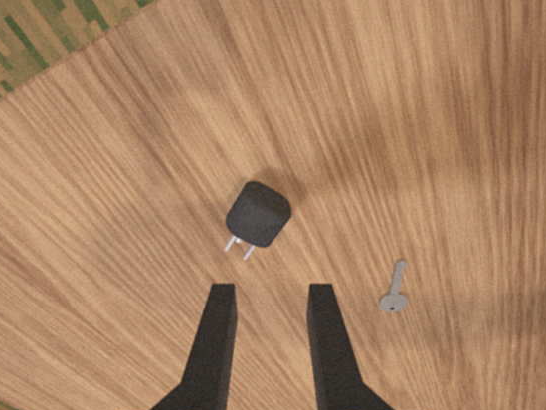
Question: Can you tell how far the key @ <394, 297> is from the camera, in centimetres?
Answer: Approx. 21 cm

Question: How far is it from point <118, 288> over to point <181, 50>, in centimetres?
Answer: Approx. 17.8 cm

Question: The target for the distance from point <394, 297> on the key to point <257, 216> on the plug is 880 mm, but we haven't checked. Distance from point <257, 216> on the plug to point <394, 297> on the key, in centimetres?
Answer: Approx. 13.3 cm

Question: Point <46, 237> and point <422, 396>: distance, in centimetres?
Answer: Approx. 36.8 cm

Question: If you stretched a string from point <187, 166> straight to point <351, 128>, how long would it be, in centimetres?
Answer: Approx. 9.4 cm

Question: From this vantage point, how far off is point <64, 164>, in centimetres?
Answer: Approx. 16.6 cm

